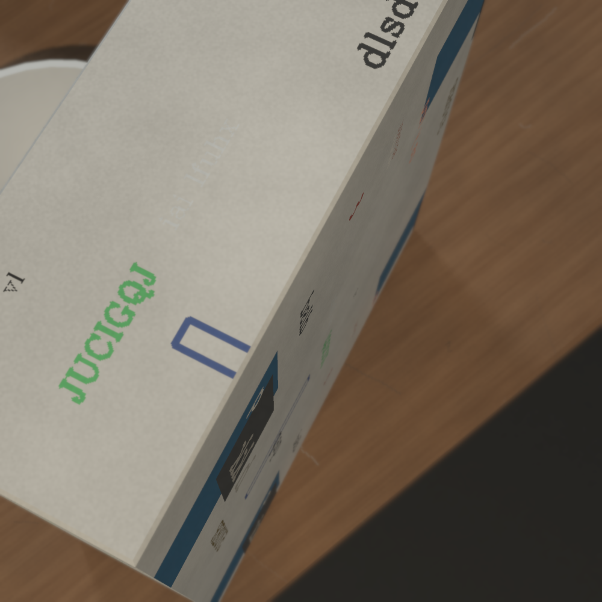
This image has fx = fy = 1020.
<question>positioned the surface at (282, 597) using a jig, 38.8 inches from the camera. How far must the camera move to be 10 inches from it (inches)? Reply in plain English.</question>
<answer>Going by the figure you gave, it's 28.8 inches.</answer>
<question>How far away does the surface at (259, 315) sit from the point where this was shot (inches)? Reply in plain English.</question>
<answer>The camera sees the surface at (259, 315) at a depth of 5.8 inches.</answer>
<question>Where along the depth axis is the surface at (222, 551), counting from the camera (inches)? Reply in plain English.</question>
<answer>The distance from the camera to the surface at (222, 551) is 9.2 inches.</answer>
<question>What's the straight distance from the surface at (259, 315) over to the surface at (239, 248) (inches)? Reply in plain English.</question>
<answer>The distance from the surface at (259, 315) to the surface at (239, 248) is 0.4 inches.</answer>
